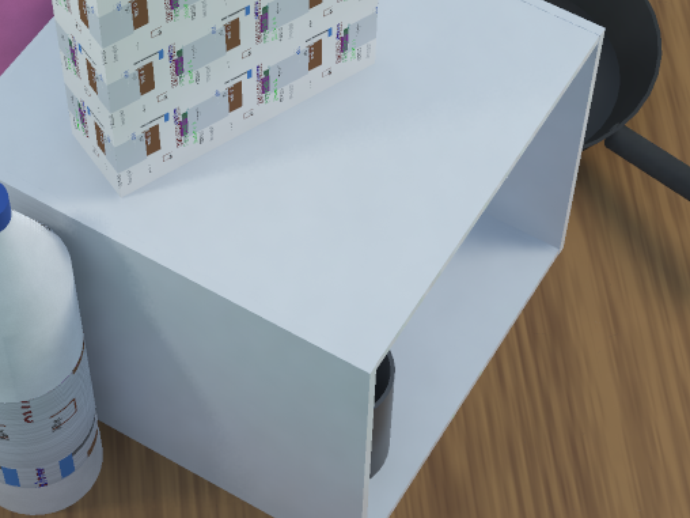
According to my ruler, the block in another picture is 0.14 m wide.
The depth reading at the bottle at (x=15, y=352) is 1.21 m.
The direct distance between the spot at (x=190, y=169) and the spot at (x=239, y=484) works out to 0.25 m.
